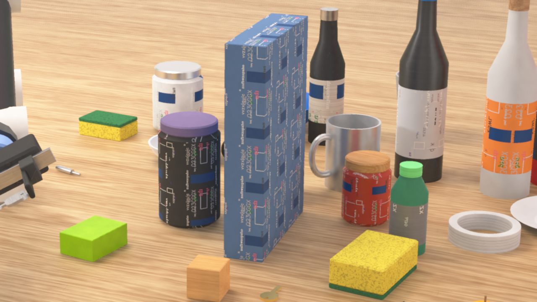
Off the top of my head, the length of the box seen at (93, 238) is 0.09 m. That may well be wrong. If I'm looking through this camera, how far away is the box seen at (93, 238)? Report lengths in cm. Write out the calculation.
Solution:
Real span ~ 9.3 cm
Edges: (62, 253), (126, 223)
Span in the image = sqrt((126 - 62)**2 + (253 - 223)**2) = 71 px
Focal length ~ 1220 px
Depth = focal length * real span / span in the image = 1220 * 9.3 / 71 = 159.8 cm
